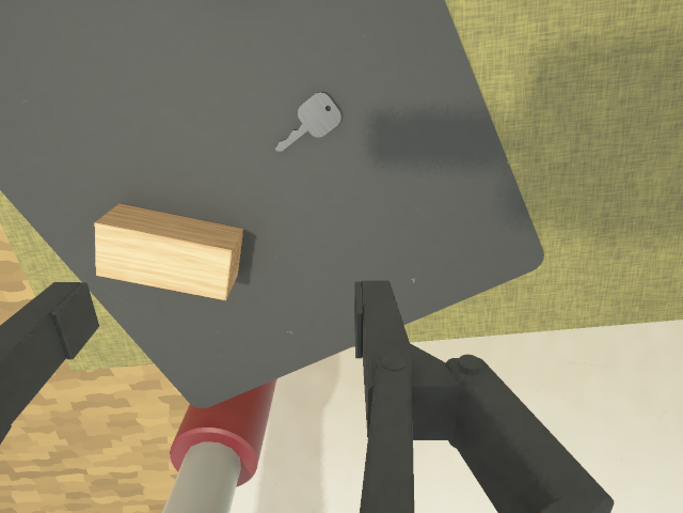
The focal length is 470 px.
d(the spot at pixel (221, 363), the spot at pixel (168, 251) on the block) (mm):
145
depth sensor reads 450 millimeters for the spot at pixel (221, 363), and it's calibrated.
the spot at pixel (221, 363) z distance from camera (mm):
450
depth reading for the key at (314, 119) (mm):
342
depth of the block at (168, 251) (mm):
350
